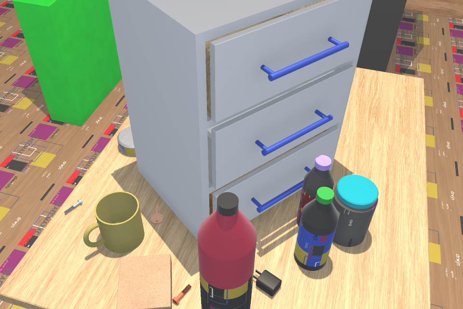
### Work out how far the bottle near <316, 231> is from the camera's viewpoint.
About 80.6 cm from the camera.

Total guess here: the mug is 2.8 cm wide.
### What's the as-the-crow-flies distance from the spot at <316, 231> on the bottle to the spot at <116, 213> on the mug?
Around 42.1 cm.

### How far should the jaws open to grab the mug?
My estimate is 9.5 cm.

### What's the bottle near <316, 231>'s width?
Around 6.5 cm across.

